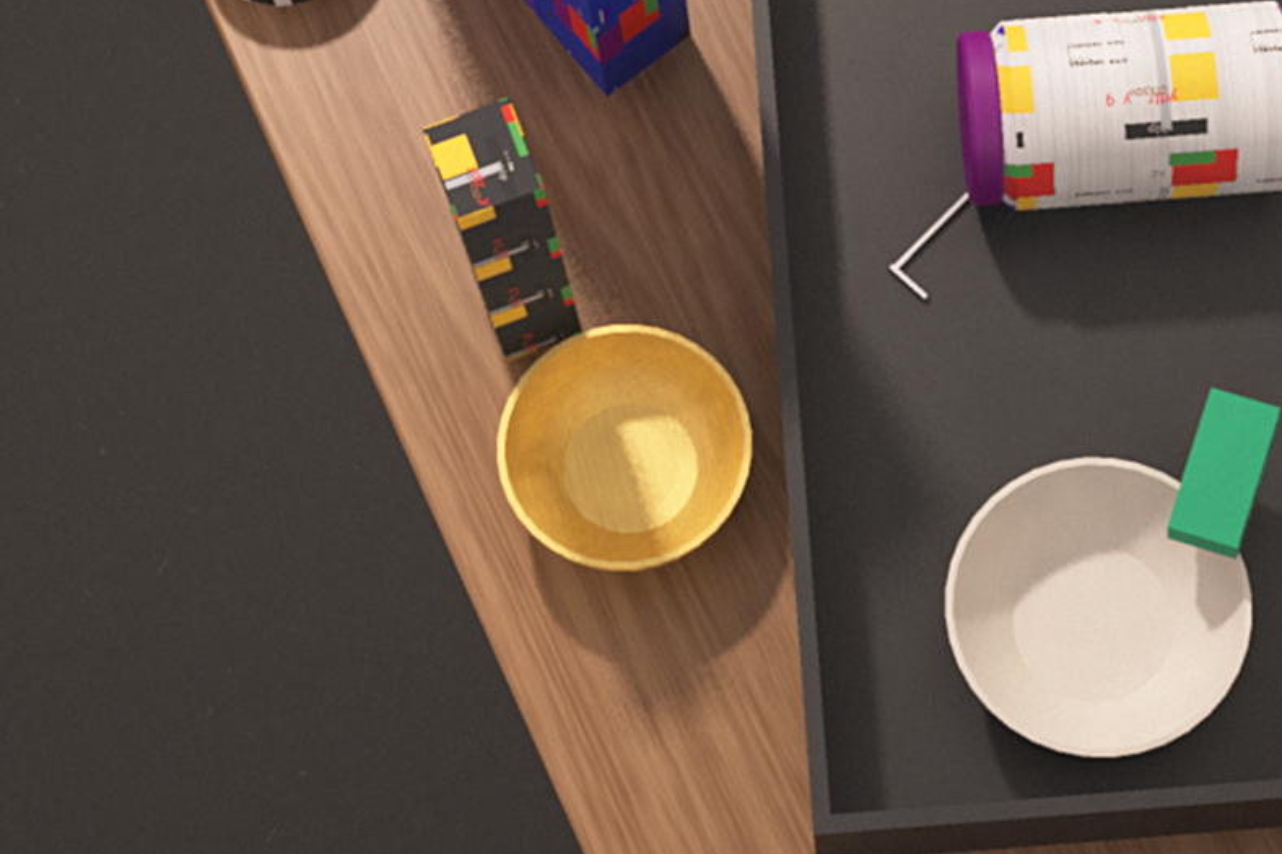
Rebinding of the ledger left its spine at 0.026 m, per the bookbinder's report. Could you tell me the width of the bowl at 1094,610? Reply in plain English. I'd put it at 0.13 m.
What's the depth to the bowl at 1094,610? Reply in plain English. Somewhere near 1.43 m.
